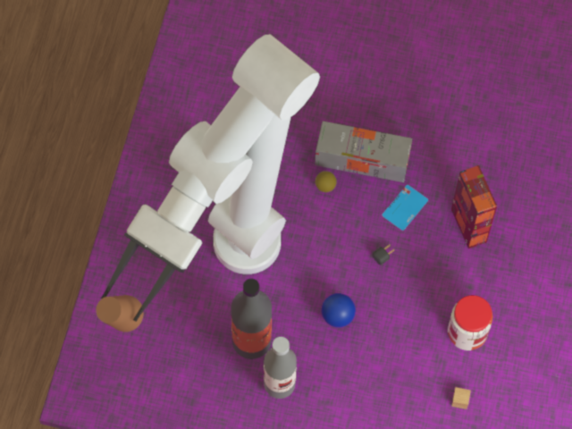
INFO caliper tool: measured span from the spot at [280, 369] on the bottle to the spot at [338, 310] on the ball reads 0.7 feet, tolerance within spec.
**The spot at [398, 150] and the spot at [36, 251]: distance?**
4 feet

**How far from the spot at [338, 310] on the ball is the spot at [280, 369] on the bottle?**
0.7 feet

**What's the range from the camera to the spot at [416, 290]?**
13.2 feet

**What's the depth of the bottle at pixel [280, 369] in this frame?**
12.4 feet

